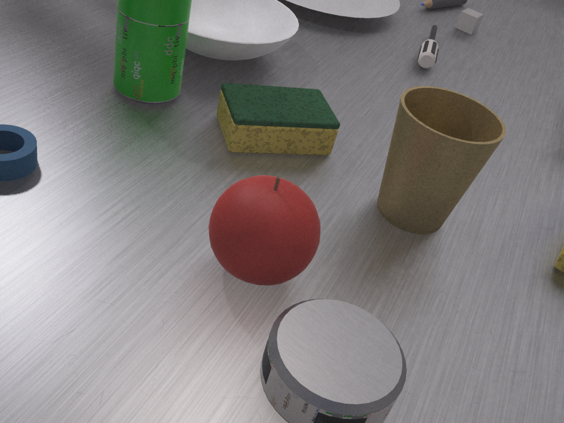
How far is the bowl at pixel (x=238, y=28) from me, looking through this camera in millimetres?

774

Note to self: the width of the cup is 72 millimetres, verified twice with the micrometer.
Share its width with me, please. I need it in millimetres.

72

